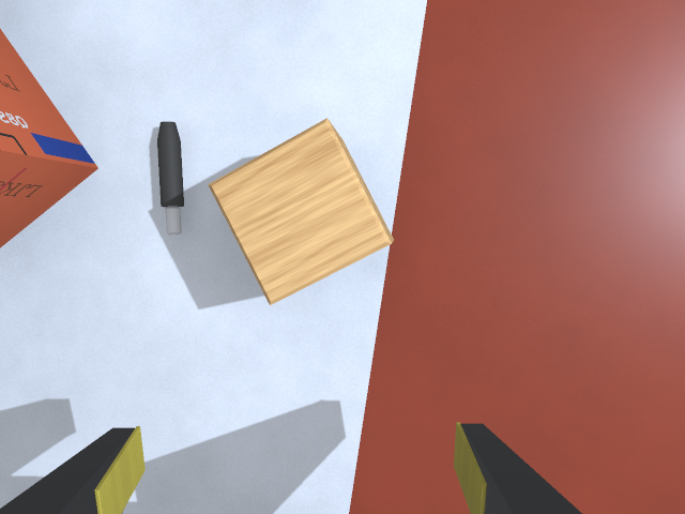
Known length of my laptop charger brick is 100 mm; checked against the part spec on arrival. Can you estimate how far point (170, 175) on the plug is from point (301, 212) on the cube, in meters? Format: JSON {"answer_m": 0.068}
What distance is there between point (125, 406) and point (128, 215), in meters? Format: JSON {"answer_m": 0.079}
